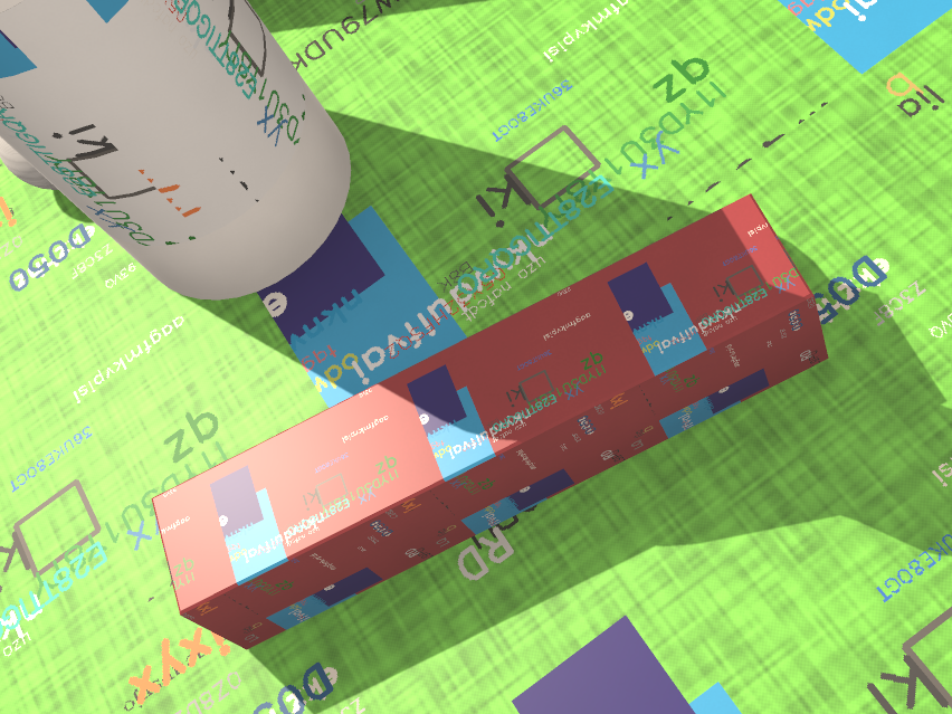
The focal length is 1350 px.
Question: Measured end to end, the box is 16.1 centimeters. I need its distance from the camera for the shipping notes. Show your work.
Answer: Physical span ≈ 16.1 cm (your figure)
Opposite edges: (173, 585), (798, 271)
Span in the image = √((798 − 173)² + (585 − 271)²) = 699 px
Distance = focal length × physical span / span in the image = 1350 × 16.1 / 699 = 31.1 cm
